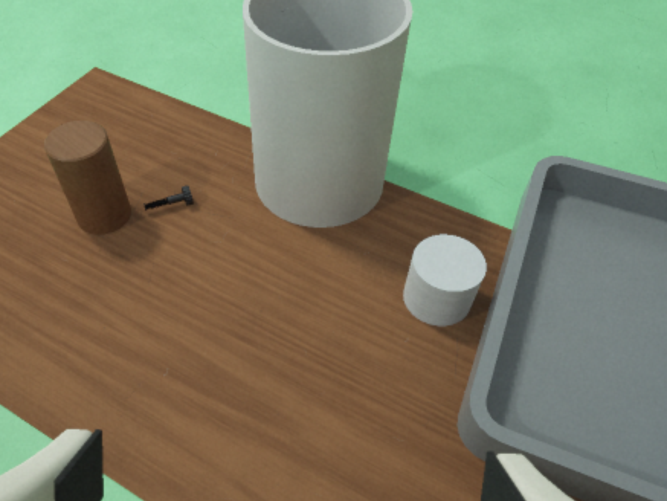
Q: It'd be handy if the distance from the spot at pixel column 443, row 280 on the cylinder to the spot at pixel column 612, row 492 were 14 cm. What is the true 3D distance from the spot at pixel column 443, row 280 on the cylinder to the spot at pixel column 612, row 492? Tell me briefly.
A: It's about 11.6 cm.
